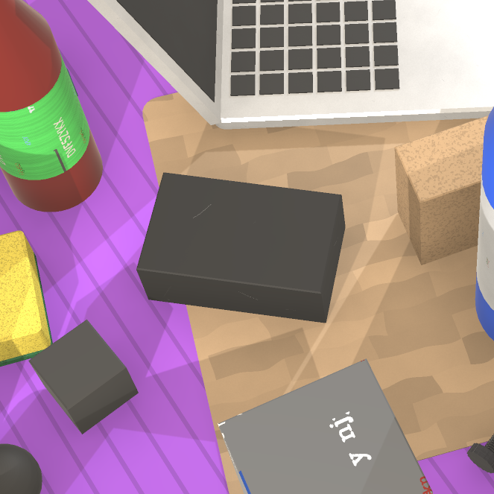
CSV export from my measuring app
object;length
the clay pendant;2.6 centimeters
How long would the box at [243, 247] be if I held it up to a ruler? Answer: Roughly 11.5 centimeters
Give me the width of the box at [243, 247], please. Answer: Roughly 7.7 centimeters
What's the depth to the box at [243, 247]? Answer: Roughly 84.1 centimeters
